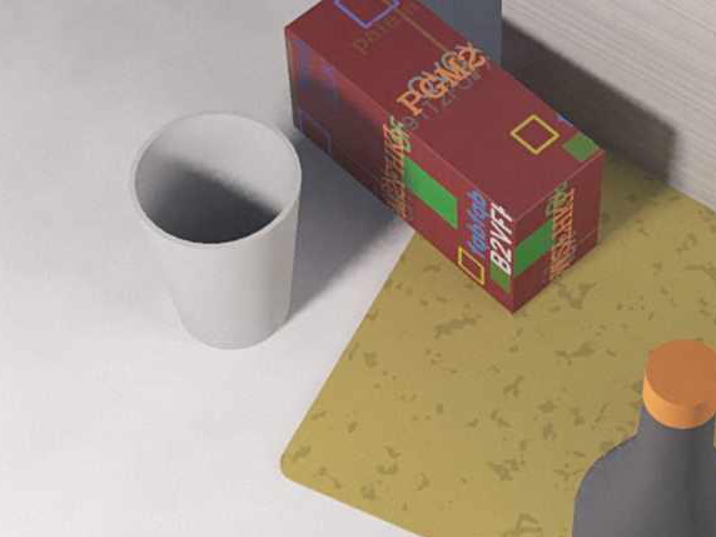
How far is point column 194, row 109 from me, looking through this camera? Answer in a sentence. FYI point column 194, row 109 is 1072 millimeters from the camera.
The camera is separated from point column 194, row 109 by 1072 millimeters.

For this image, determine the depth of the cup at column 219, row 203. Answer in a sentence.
The depth at the cup at column 219, row 203 is 998 millimeters.

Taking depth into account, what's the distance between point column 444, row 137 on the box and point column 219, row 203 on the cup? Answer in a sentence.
Point column 444, row 137 on the box and point column 219, row 203 on the cup are 99 millimeters apart.

